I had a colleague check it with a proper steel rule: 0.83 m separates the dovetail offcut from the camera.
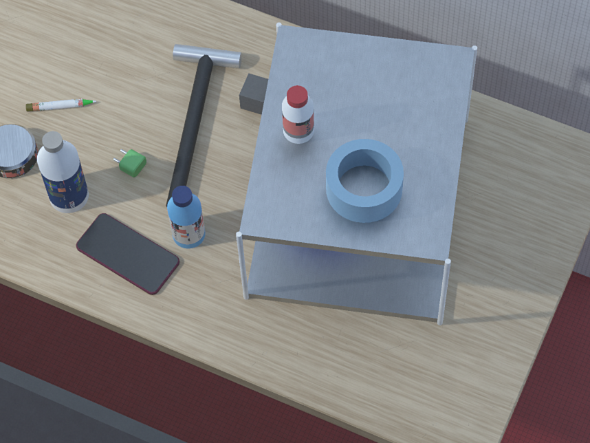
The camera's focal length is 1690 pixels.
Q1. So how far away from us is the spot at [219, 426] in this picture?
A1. Approx. 3.46 m.

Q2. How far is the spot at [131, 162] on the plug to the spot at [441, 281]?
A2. Approx. 0.52 m.

